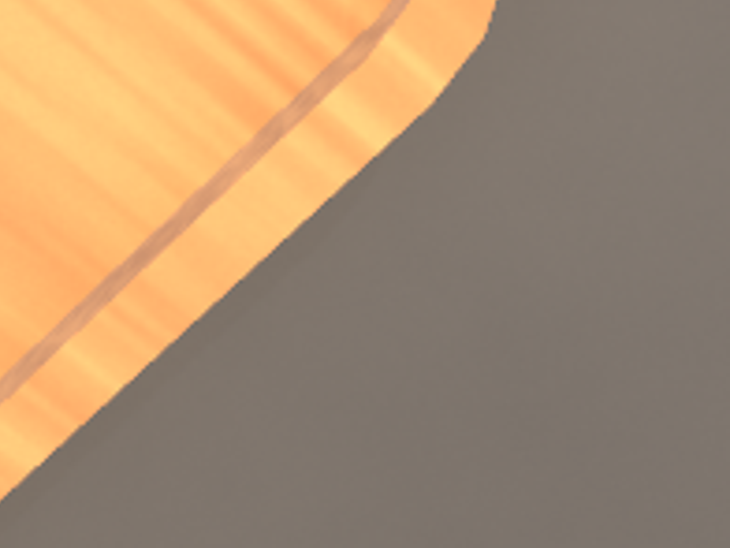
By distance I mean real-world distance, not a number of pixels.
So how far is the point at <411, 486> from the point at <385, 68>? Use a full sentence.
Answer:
The vector from the point at <411, 486> to the point at <385, 68> has a length of 5.5 cm.
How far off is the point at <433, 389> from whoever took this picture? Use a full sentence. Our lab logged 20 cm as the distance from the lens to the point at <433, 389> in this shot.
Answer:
The z-distance from the camera to the point at <433, 389> is 20 cm.
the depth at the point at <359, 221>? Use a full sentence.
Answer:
Seen from the camera, the point at <359, 221> lies at a depth of 19.1 cm.
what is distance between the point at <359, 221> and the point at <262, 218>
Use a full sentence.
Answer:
In the real scene, the point at <359, 221> and the point at <262, 218> are separated by 1.6 cm, point to point.
